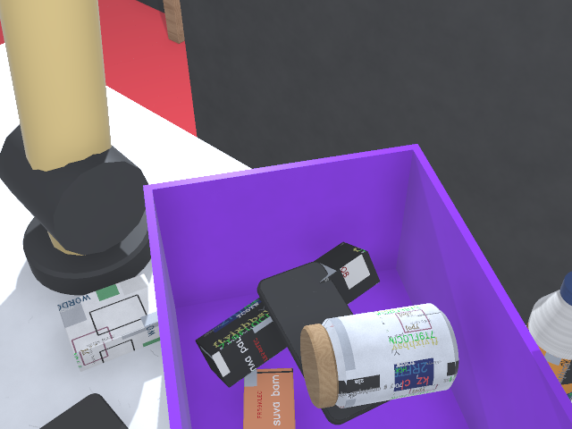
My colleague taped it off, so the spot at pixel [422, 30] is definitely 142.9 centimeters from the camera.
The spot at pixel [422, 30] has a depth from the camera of 142.9 centimeters.
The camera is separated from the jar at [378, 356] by 71.2 centimeters.
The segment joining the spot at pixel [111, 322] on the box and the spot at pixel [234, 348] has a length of 20.5 centimeters.
